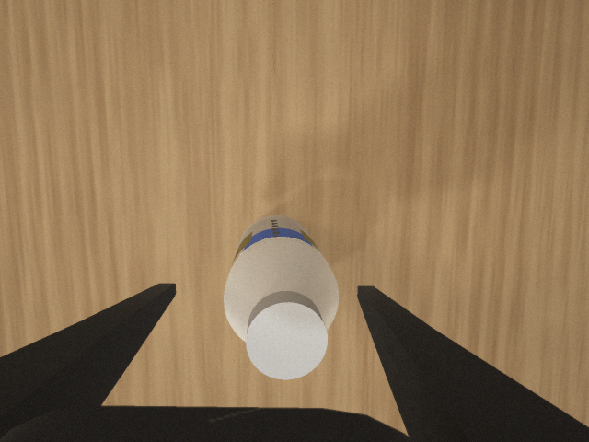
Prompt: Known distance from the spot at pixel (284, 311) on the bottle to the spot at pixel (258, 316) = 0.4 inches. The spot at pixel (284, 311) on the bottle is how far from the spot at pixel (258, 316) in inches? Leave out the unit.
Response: 0.4

